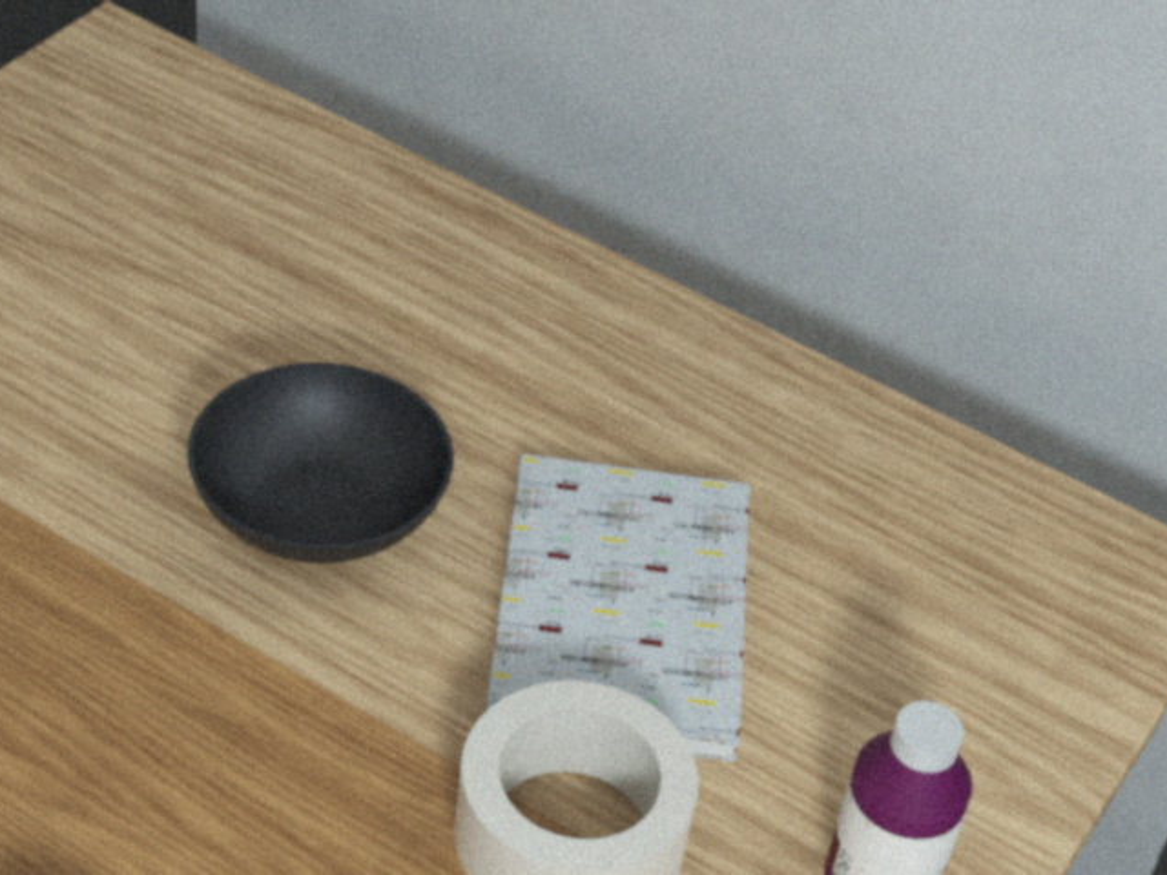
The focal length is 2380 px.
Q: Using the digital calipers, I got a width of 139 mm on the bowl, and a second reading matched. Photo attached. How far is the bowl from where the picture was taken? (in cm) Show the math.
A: Real size = 13.9 cm (as stated)
Opposite edges: (188, 463), (453, 463)
Size in the image = 453 - 188 = 265 px
Distance = focal length * real size / size in the image = 2380 * 13.9 / 265 = 124.8 cm
